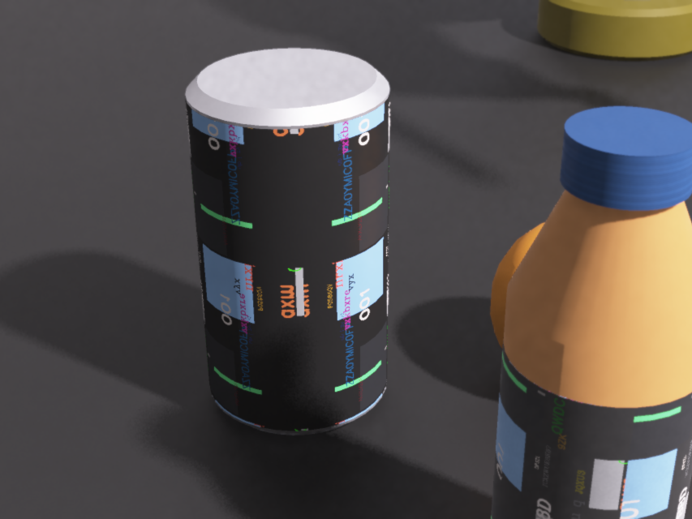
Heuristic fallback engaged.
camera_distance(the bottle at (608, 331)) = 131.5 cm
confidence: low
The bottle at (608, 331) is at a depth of 25.1 cm.
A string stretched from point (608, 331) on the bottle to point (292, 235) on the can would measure 12.5 cm.
